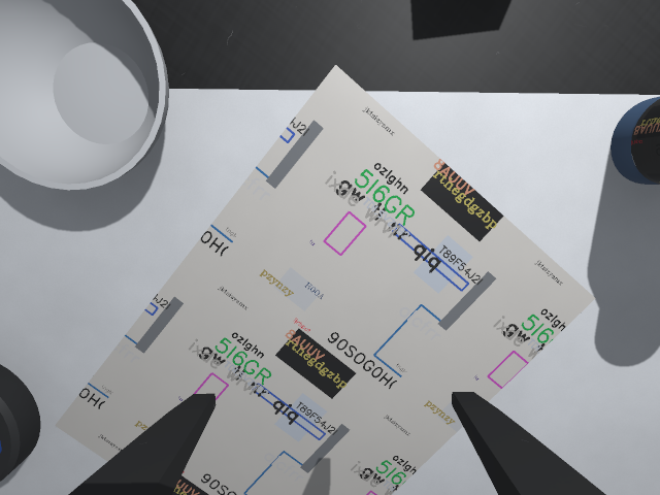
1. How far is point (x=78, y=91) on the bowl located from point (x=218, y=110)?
around 3 inches
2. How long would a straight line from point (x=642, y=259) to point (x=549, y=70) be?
around 5 inches
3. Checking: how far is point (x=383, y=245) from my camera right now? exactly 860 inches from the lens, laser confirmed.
Roughly 8.9 inches. The 860 inches figure must have the wrong number or unit.
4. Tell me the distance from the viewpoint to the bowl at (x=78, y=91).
around 8.2 inches
